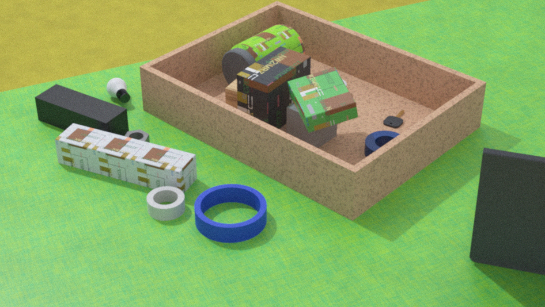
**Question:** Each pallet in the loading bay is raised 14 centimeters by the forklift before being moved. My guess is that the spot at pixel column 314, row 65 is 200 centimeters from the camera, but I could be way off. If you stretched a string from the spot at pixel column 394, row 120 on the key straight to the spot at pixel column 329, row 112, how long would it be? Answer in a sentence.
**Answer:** The distance is about 16 centimeters.

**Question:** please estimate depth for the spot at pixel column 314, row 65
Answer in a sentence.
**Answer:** I'd estimate 156 centimeters.

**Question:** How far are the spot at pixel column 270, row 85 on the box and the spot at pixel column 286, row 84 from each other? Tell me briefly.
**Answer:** Looks like 4 centimeters.

